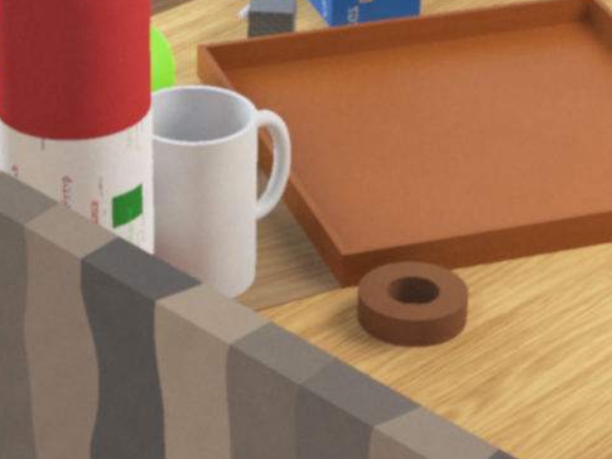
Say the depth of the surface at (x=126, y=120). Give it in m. 1.32
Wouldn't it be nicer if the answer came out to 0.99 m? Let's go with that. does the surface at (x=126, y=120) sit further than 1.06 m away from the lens Yep
